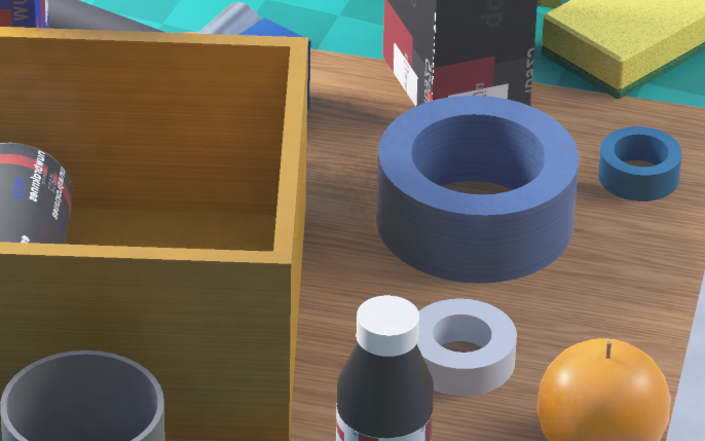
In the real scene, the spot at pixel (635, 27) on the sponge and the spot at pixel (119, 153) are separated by 0.3 metres, point to point.
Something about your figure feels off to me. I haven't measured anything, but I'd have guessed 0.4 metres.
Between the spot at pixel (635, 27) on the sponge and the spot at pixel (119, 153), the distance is 0.3 metres.
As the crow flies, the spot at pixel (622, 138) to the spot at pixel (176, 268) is 0.4 metres.
